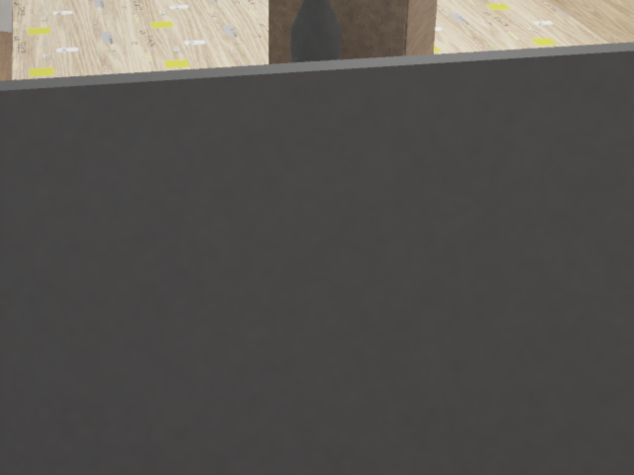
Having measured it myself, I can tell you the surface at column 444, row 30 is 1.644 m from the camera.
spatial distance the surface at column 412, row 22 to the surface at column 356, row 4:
0.069 m
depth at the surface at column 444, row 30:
1.644 m
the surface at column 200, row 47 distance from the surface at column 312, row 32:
0.415 m
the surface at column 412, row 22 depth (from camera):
1.24 m
